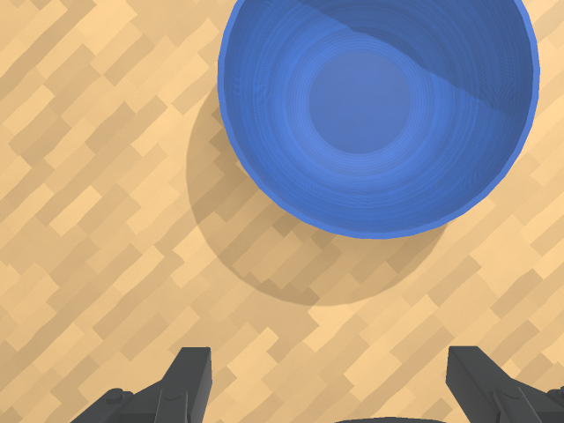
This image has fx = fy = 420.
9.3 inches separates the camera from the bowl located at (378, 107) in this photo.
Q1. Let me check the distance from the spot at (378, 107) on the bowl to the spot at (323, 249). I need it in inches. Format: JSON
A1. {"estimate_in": 3.4}

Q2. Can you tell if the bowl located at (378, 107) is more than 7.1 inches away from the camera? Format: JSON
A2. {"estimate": true}

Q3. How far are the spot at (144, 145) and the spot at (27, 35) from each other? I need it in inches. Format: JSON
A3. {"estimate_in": 3.7}

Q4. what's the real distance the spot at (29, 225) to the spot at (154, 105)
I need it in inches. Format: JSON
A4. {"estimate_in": 4}

